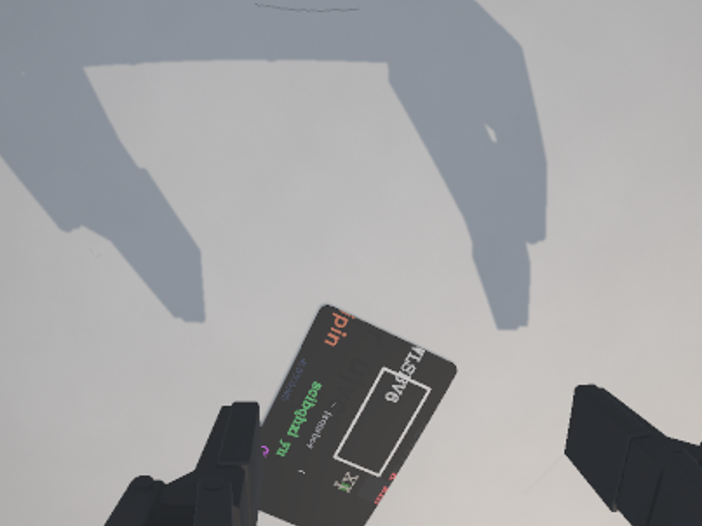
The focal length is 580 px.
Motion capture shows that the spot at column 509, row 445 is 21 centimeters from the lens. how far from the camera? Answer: 21 centimeters
